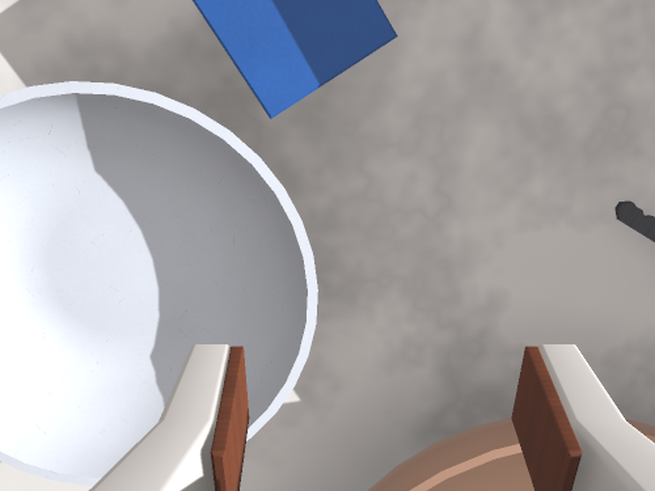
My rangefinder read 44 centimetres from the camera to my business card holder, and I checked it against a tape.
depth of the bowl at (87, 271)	21.7 centimetres.
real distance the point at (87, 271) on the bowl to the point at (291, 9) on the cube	11 centimetres.
